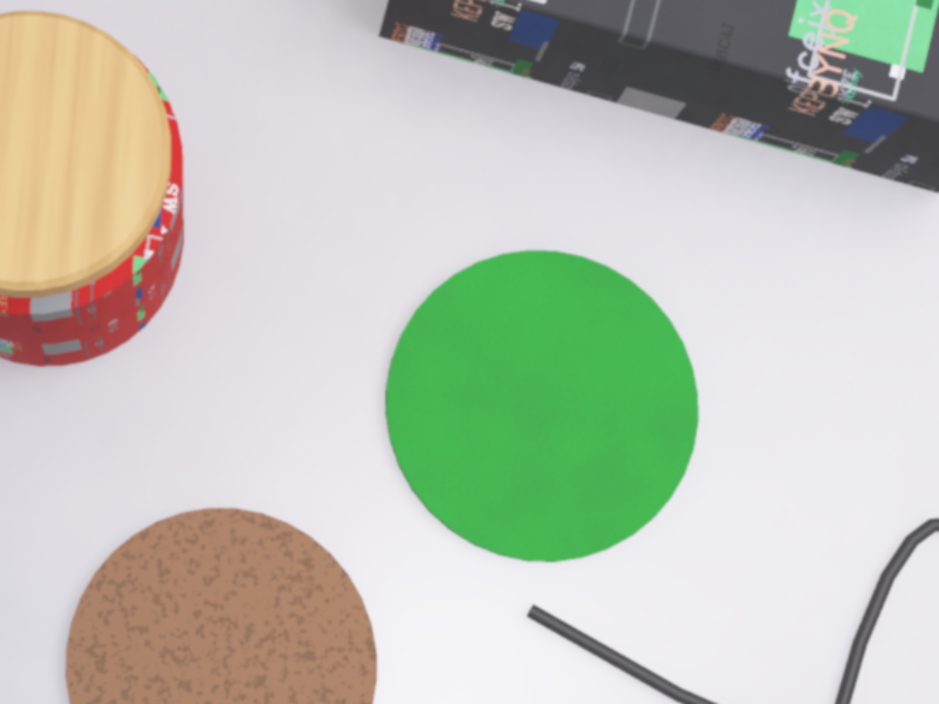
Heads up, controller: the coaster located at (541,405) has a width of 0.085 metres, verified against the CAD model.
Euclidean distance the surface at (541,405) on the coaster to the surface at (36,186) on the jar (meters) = 0.172
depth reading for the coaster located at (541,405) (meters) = 0.683
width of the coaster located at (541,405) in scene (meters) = 0.085
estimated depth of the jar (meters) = 0.59
